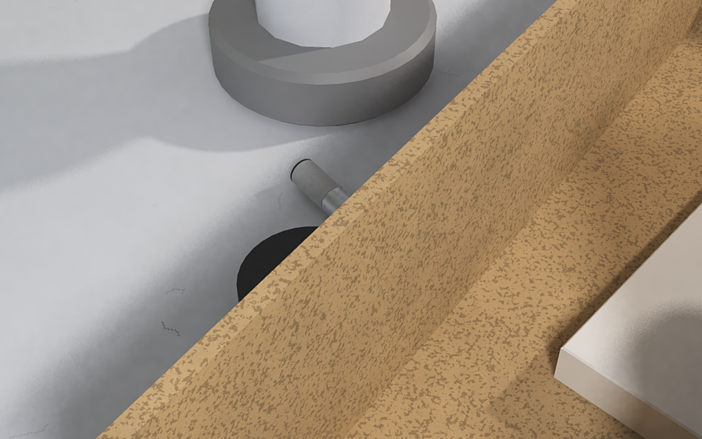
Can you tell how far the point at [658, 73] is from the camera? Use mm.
567
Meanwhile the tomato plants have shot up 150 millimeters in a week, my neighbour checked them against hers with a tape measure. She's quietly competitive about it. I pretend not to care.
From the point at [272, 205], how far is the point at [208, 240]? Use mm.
37
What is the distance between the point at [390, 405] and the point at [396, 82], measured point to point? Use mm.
190
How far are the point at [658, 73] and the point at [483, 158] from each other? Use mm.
217
